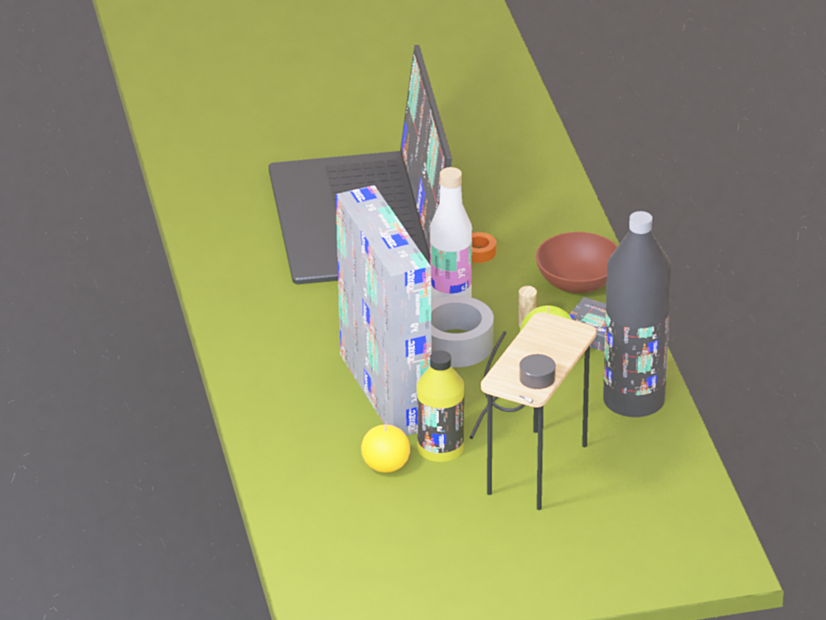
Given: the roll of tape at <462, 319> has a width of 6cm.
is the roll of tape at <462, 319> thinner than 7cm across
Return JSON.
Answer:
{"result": true}
